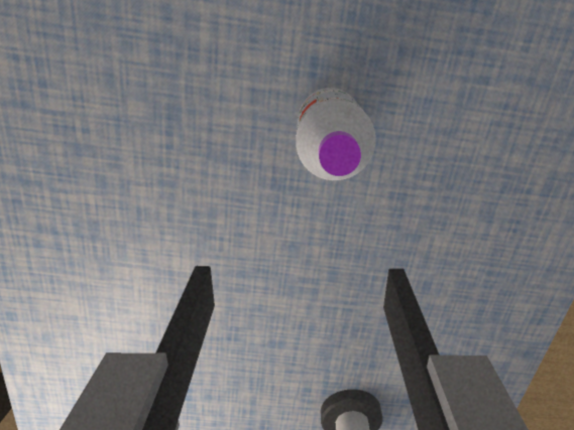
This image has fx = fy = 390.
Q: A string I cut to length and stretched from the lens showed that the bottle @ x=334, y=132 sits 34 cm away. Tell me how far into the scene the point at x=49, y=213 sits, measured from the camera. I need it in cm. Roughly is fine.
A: 55
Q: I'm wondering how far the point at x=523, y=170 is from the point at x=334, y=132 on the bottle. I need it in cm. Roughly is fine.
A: 31
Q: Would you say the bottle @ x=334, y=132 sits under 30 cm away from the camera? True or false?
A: false
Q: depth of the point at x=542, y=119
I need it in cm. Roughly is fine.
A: 47
